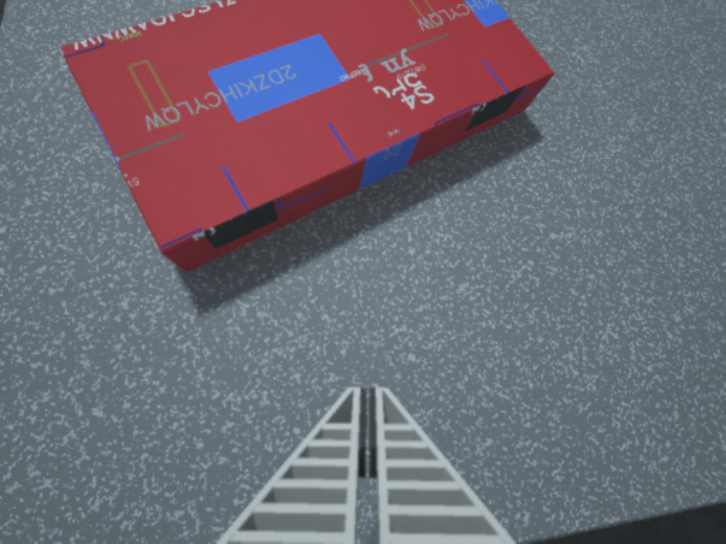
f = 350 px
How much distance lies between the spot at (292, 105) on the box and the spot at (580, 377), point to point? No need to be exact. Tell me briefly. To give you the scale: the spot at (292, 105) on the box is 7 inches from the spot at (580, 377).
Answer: Using the given value, 7 inches.
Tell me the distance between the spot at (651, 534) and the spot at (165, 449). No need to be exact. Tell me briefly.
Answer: It comes to 46 inches.
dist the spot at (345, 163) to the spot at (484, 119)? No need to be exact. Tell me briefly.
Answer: Straight line: 3 inches.
